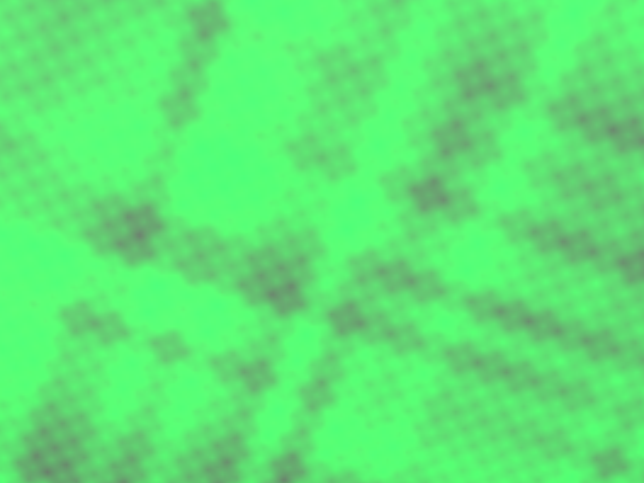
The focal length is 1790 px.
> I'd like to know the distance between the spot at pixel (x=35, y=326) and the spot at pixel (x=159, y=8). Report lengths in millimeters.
31 mm.
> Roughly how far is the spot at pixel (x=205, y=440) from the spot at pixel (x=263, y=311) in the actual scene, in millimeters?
14 mm.
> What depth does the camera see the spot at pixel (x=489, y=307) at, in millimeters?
153 mm.
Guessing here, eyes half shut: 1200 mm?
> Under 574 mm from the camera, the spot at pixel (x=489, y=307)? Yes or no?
Yes.
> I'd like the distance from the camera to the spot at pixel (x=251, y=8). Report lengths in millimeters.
144 mm.
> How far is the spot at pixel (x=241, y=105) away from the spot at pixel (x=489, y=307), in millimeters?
27 mm.
